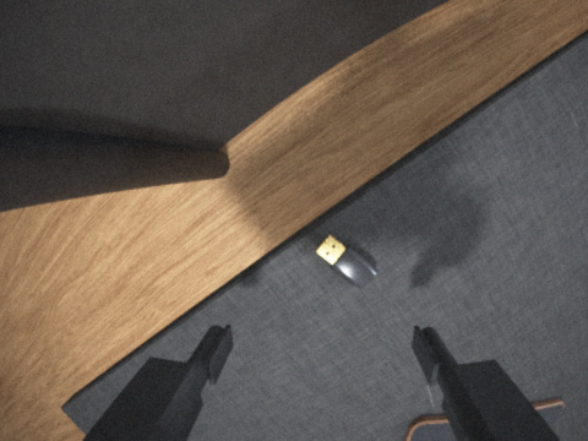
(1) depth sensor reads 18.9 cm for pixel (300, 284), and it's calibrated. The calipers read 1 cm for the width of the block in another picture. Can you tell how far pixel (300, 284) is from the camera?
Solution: 18.9 cm.
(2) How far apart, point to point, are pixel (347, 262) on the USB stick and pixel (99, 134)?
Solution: About 42.4 cm.
